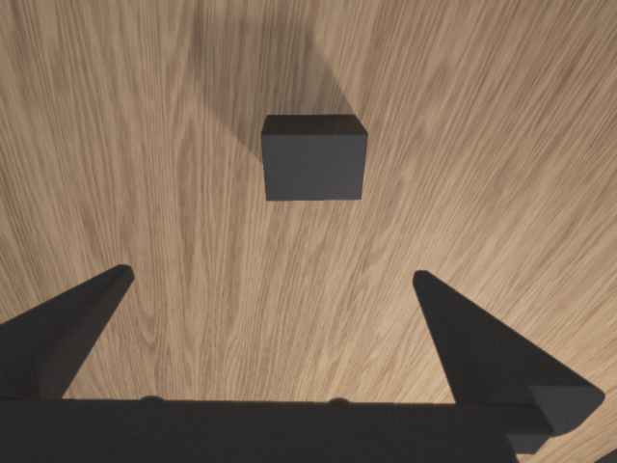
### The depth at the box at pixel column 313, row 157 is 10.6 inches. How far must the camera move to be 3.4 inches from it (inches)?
Going by the figure you gave, it's 7.2 inches.

